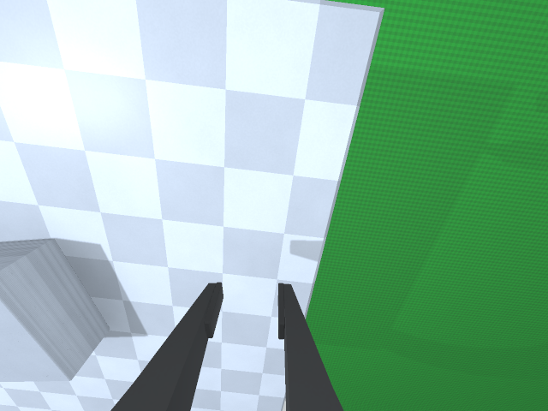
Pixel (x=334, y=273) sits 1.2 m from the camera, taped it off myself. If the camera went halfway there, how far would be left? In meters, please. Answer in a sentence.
That would be 0.6 m.
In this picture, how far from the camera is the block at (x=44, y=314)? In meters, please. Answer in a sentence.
Seen from the camera, the block at (x=44, y=314) lies at a depth of 0.122 m.
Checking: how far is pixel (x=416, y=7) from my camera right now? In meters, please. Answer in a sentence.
Along the camera's viewing axis, pixel (x=416, y=7) is 0.717 m out.
